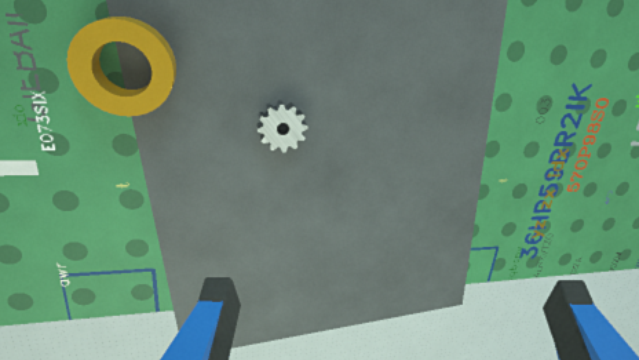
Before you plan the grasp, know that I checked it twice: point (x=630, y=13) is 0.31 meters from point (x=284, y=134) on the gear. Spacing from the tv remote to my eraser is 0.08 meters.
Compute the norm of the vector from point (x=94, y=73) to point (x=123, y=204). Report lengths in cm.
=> 10
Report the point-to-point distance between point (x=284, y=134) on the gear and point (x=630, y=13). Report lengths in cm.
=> 31
